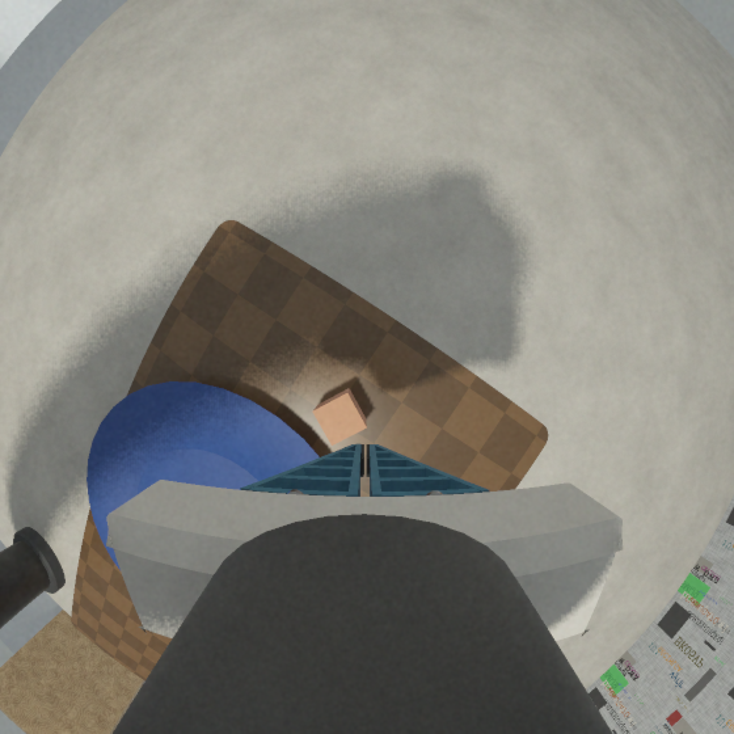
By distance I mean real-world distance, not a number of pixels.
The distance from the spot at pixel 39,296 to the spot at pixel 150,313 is 16.1 cm.
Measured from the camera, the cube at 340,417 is 20.3 cm away.
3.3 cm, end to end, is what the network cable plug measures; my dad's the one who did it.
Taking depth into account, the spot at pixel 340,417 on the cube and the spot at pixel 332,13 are 39 cm apart.
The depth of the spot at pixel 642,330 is 22.7 cm.
